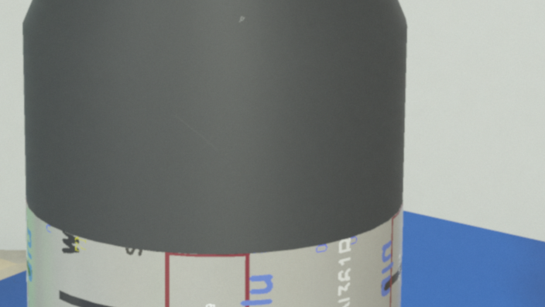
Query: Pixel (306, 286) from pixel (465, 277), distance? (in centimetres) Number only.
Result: 45.1
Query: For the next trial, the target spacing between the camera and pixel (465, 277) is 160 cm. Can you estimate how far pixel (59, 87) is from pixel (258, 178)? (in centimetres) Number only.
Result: 4.2
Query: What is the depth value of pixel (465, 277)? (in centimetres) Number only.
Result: 93.5
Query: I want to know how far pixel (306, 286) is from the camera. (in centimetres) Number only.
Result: 48.9
